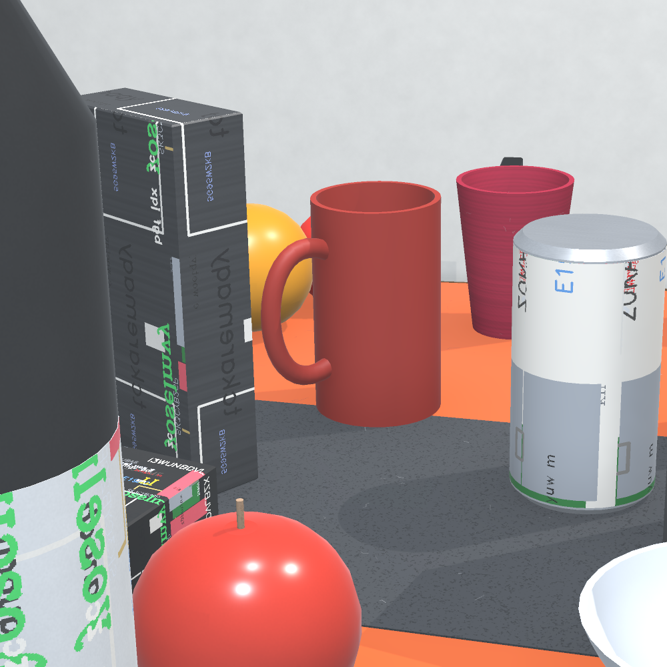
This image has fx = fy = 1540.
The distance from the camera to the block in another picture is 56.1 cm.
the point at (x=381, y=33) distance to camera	393.1 cm
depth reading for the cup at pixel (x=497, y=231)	87.4 cm
